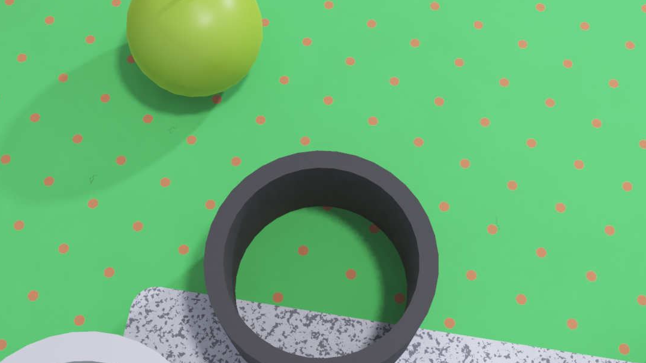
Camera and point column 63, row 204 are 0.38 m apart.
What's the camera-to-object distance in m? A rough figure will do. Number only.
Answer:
0.38
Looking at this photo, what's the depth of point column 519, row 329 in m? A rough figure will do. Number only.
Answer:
0.36
